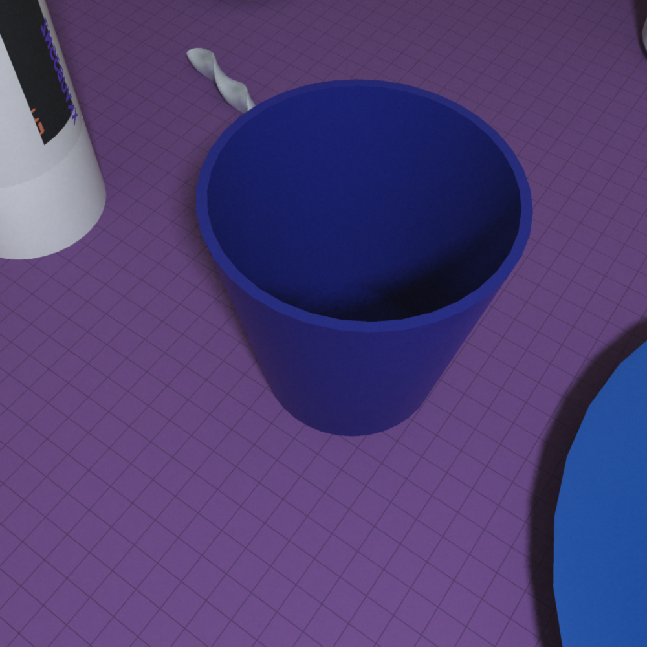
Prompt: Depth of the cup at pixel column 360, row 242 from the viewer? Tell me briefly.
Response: In camera coordinates, the cup at pixel column 360, row 242 has a depth of 27.4 cm.

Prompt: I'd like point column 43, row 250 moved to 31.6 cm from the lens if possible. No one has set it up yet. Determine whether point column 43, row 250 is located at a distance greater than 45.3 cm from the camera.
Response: No

